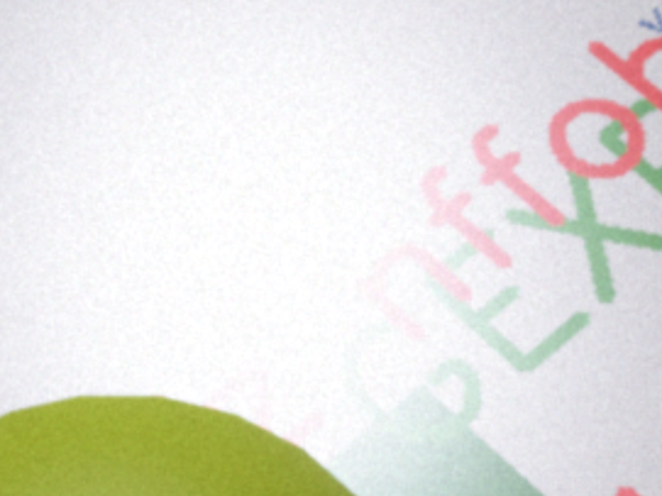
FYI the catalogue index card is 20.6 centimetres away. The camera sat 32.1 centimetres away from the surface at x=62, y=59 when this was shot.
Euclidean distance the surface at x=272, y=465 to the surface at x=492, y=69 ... 8.3 centimetres
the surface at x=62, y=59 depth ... 32.1 centimetres
